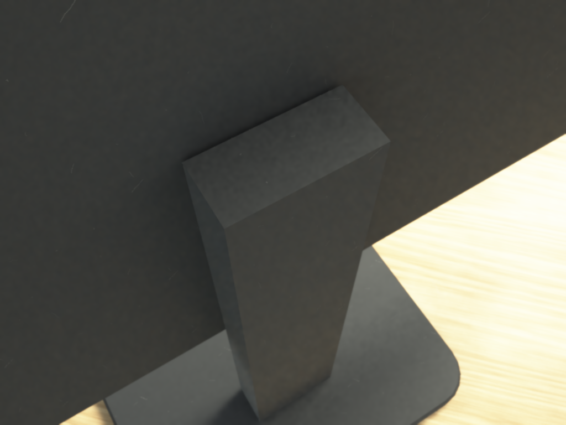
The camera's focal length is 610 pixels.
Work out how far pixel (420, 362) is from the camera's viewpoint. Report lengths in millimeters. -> 417 millimetres
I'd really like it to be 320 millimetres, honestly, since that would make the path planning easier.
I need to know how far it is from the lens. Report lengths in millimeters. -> 417 millimetres
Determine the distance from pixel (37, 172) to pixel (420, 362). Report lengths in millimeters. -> 330 millimetres
